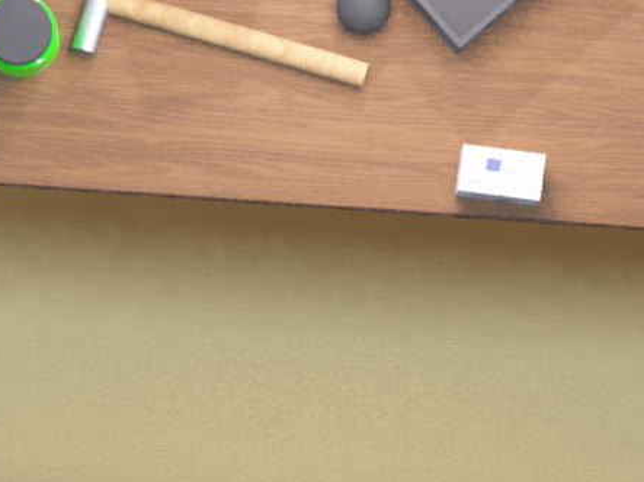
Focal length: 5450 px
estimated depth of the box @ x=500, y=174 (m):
5.3
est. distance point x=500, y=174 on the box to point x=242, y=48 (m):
0.29
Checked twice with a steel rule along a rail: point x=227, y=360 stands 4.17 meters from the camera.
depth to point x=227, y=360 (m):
4.17
